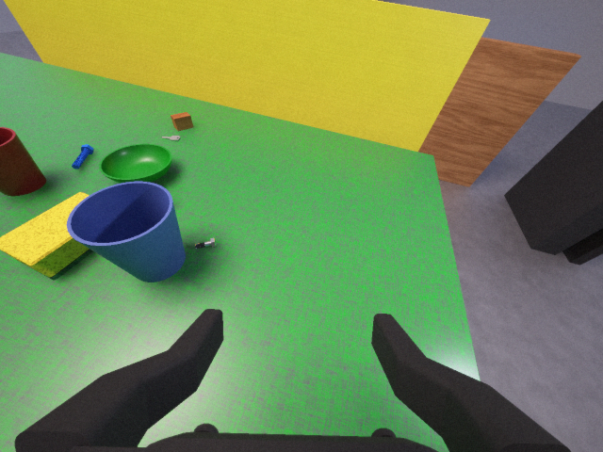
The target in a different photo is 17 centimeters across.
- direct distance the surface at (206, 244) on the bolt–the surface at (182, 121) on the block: 35.4 centimeters
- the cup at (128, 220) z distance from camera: 26.9 centimeters
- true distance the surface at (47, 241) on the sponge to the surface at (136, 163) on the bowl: 20.6 centimeters
